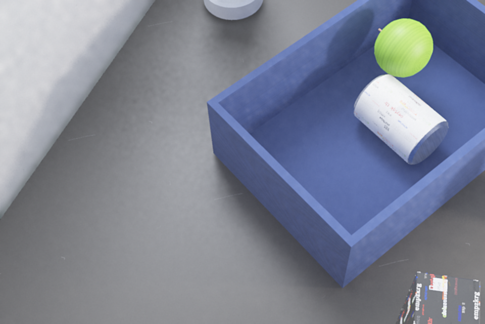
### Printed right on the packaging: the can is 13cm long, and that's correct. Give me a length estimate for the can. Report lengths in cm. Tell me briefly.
13 centimeters.

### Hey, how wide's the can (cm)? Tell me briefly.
7.5 centimeters

